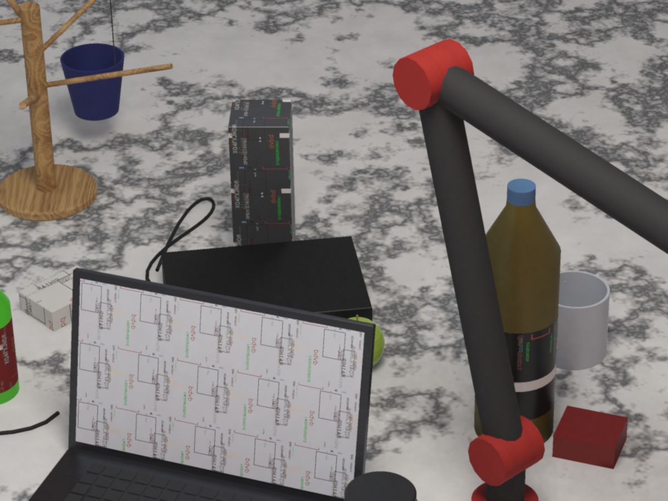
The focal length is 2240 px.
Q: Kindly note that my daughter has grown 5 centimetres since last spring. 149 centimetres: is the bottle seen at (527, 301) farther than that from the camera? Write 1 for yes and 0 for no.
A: 1
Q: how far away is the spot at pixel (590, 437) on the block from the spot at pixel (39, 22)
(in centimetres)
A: 90
